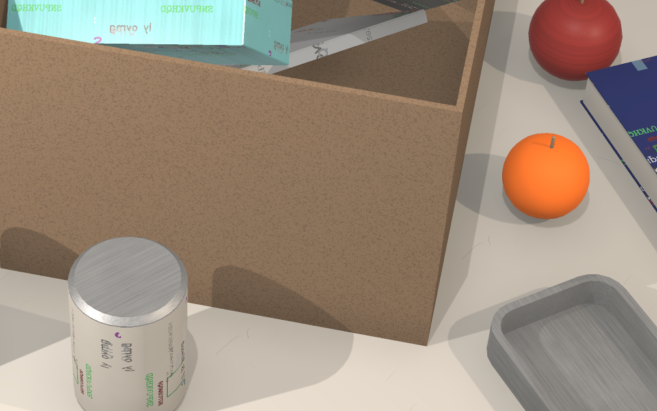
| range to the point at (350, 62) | 58.9 in. |
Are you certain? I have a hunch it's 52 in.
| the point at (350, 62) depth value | 58.9 in. |
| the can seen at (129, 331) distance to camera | 46.1 in. |
